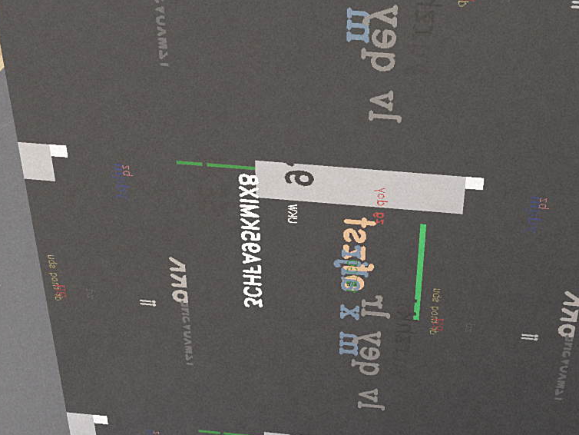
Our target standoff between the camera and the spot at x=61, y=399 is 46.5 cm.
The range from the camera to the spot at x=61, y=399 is 58.2 cm.
